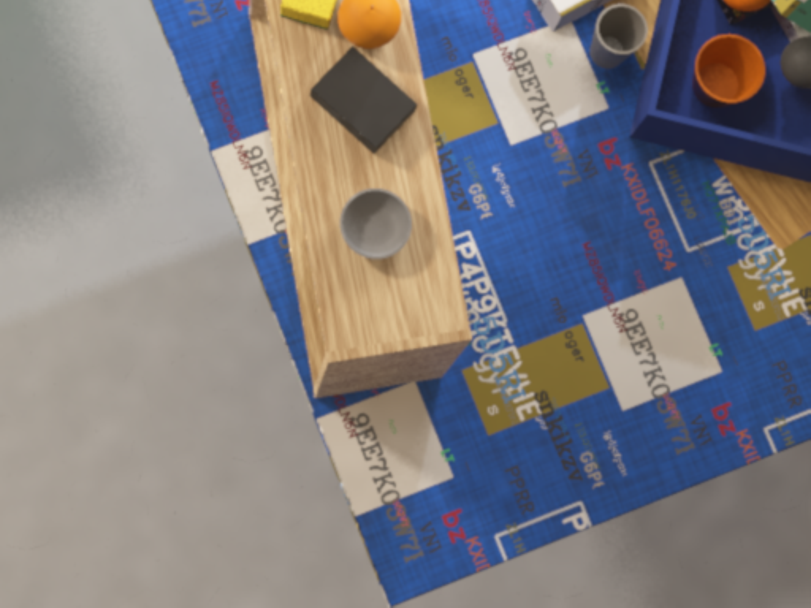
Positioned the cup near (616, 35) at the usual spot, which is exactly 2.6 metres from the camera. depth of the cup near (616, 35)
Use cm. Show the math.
Depth ≈ 260.0 cm (your figure)
There's nothing to calculate: the depth is 260.0 cm.
